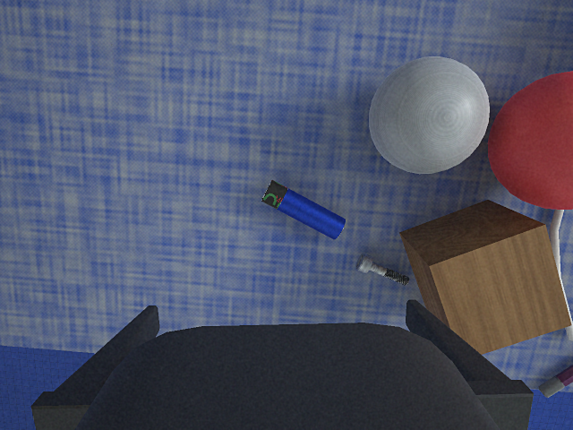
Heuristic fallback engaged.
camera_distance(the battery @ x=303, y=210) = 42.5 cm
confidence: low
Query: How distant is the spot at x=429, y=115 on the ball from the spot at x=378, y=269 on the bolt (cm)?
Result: 10.3 cm
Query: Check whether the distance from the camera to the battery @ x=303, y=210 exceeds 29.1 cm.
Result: no
